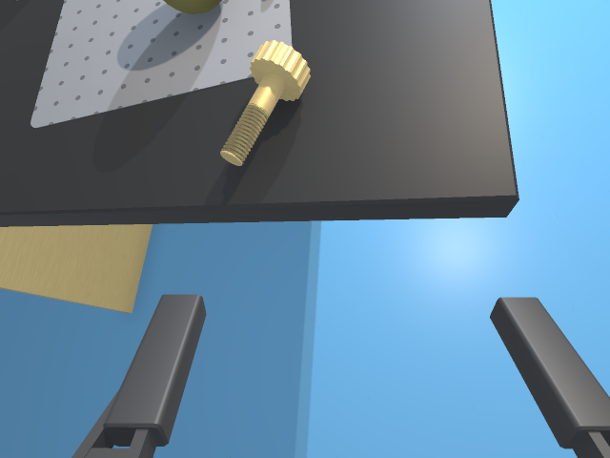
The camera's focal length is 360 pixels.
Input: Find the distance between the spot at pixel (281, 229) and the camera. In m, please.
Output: 0.955
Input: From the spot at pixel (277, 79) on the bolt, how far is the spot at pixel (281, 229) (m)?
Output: 0.732
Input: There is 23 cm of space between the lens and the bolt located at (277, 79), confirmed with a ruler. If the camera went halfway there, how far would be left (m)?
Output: 0.115
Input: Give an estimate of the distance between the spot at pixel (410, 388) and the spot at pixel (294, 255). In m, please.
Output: 0.401
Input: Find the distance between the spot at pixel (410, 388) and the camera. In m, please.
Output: 0.749
